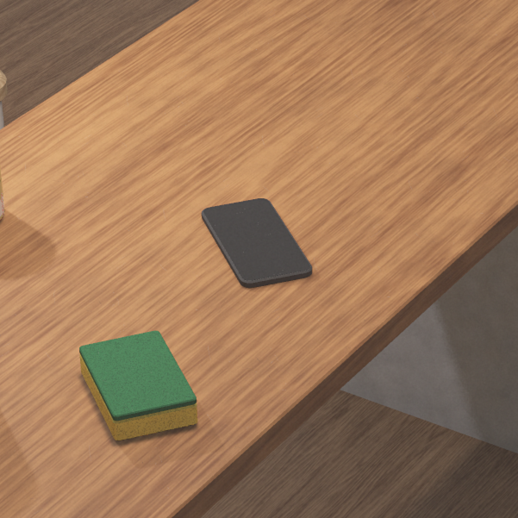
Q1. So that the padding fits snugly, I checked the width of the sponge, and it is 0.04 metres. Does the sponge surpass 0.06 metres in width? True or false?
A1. False

